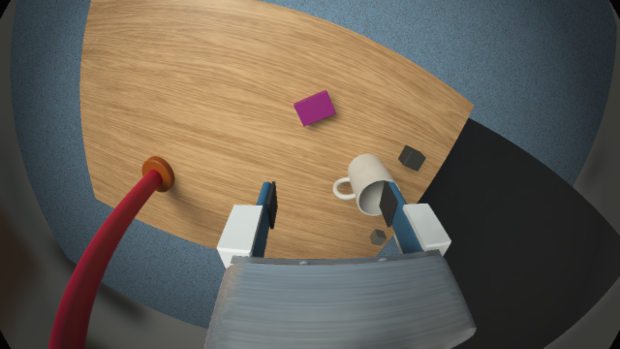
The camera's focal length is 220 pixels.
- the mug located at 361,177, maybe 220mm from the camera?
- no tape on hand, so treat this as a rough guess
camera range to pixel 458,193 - 686mm
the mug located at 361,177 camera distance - 364mm
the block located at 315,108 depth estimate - 350mm
